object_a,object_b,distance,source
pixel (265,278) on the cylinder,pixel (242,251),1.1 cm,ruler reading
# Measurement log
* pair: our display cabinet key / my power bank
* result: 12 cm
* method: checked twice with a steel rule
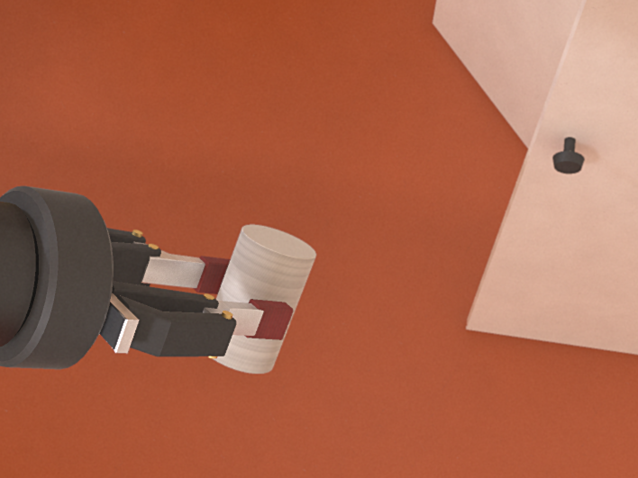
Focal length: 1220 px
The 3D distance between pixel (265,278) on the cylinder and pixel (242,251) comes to 1.1 cm.
